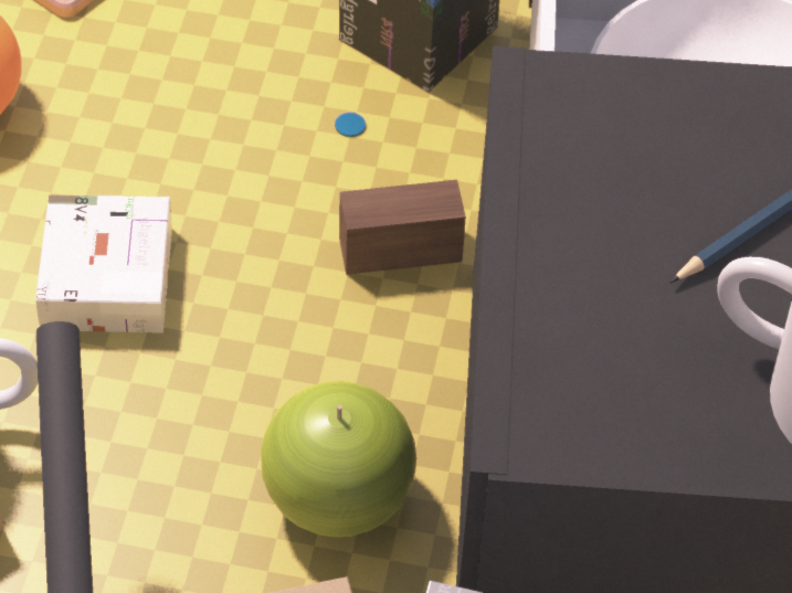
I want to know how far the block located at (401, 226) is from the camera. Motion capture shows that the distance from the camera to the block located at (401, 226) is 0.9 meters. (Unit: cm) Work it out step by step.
Depth = 90.0 cm (from the question)
No estimate is needed, so the answer is 90.0 cm.
